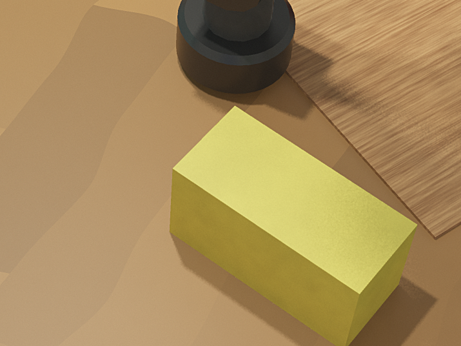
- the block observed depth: 0.75 meters
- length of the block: 0.14 meters
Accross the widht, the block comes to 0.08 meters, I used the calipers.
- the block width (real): 0.08 meters
